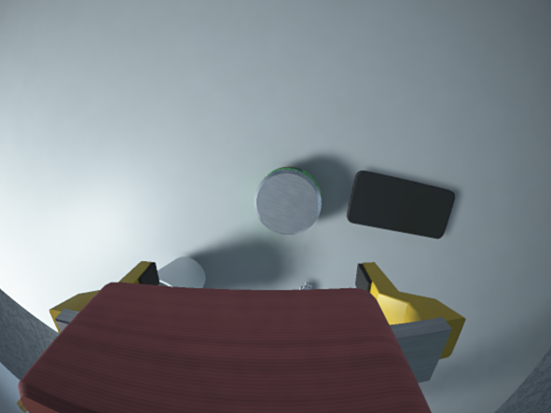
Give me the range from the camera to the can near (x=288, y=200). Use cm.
Looks like 34.7 centimeters.
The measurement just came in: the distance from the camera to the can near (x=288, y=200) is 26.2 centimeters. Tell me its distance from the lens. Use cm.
The stated value is 26.2 centimeters.
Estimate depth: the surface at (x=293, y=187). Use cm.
25.8 centimeters from the camera.
